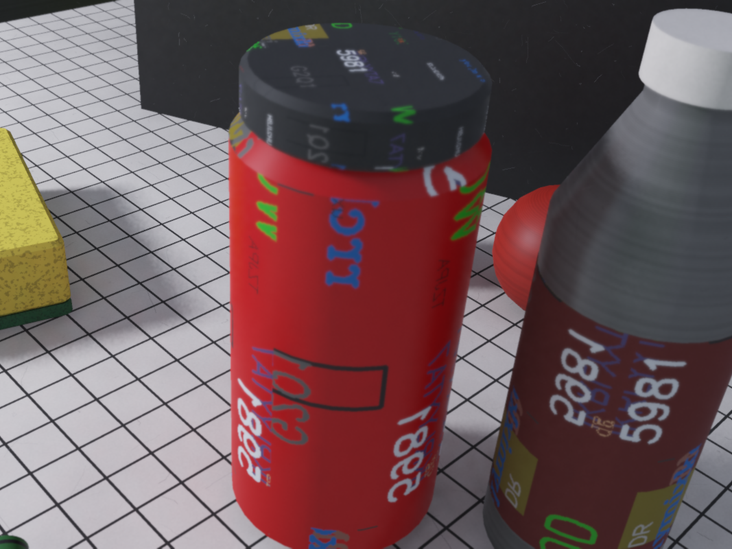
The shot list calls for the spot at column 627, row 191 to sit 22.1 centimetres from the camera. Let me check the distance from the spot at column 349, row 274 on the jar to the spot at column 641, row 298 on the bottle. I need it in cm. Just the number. 7
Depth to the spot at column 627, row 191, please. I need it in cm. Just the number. 21.5
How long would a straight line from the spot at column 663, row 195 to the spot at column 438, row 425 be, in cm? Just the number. 9.8
